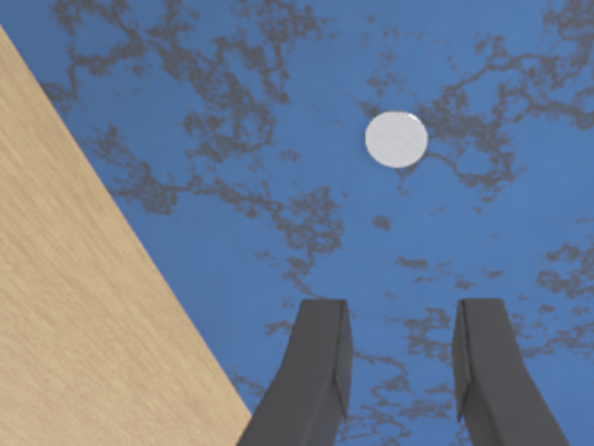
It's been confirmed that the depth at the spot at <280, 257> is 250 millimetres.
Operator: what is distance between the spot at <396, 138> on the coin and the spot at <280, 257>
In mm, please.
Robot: It comes to 96 millimetres.
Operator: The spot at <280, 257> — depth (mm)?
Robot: Using the given value, 250 millimetres.
